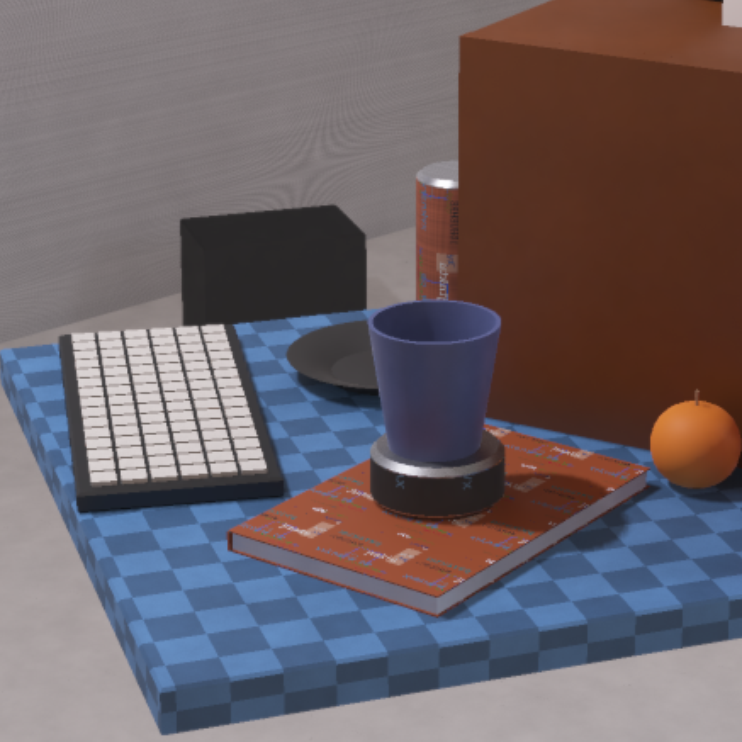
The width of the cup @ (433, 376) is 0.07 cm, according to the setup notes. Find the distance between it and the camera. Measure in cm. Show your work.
0.07 cm can't be right, so I'll go by the picture.
True size ≈ 6.9 cm
Edge pixels: (377, 381), (489, 381)
Apparent size = 489 - 377 = 112 px
Focal length ≈ 2480 px
Depth = focal length × true size / apparent size = 2480 × 6.9 / 112 = 152.8 cm
